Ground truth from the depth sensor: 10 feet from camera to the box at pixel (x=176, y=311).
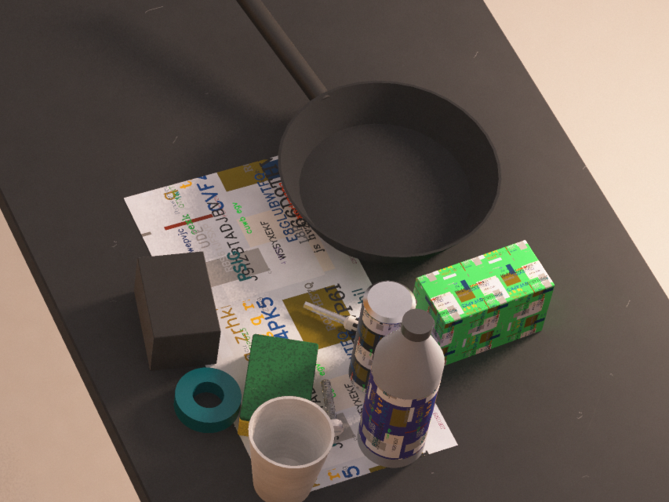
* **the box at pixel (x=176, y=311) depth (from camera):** 10 feet
